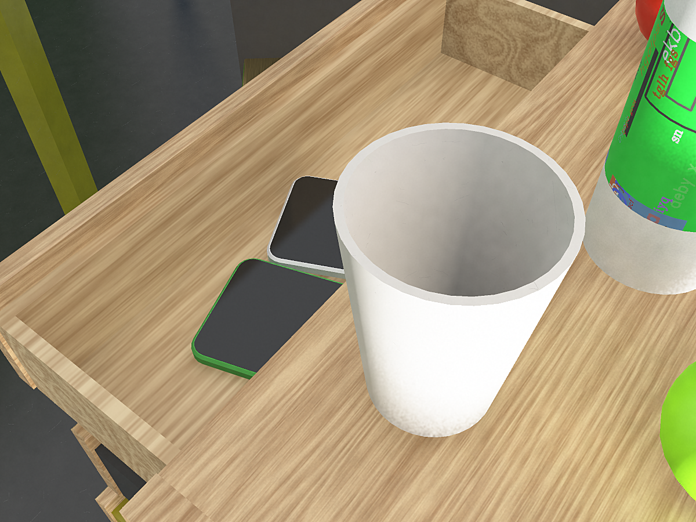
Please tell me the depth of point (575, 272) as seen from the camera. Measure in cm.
~31.9 centimeters
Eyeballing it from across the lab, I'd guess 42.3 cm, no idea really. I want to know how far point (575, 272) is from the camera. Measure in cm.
~31.9 centimeters
